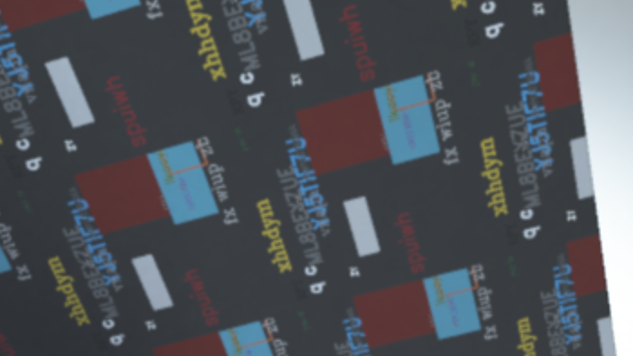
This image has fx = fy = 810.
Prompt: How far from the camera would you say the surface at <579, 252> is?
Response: The camera sees the surface at <579, 252> at a depth of 0.214 m.

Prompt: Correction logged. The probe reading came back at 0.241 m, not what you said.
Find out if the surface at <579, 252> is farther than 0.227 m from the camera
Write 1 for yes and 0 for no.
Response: 1

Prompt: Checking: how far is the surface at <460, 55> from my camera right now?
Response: The surface at <460, 55> sits 0.209 m from the camera.

